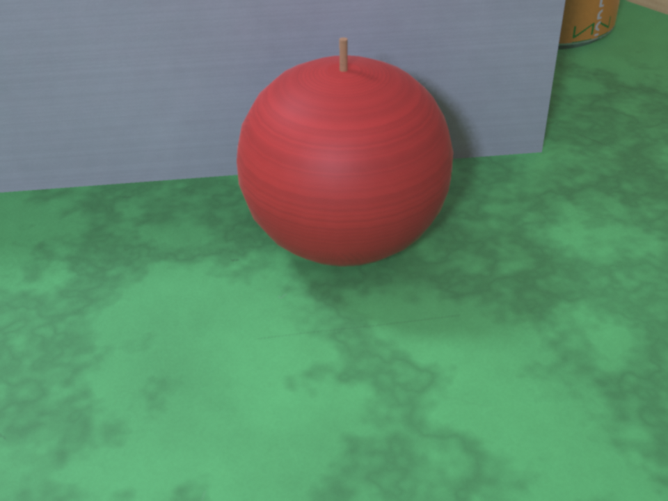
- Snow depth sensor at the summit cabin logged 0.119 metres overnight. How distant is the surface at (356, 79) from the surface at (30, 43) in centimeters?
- roughly 12.1 cm
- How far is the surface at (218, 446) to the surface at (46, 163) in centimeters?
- roughly 15.1 cm
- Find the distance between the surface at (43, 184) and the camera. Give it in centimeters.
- roughly 33.2 cm
